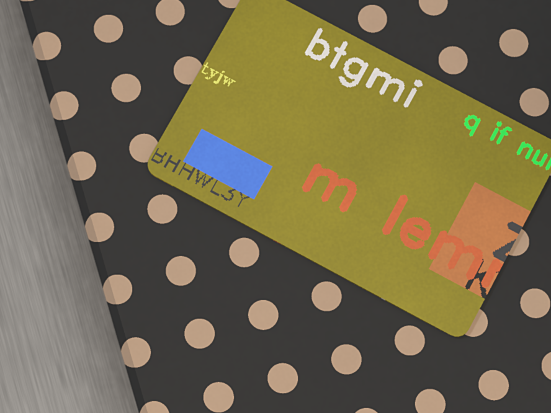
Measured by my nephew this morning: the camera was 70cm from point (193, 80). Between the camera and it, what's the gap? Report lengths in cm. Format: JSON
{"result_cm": 70}

